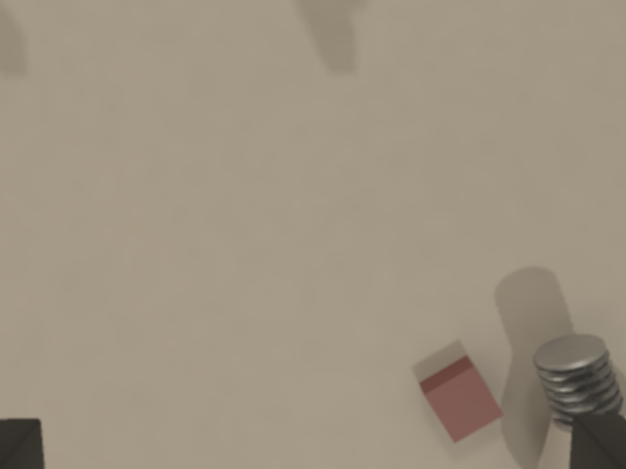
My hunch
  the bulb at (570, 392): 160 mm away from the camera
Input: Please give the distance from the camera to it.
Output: Roughly 227 mm.
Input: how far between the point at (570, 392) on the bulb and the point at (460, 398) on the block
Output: Roughly 42 mm.
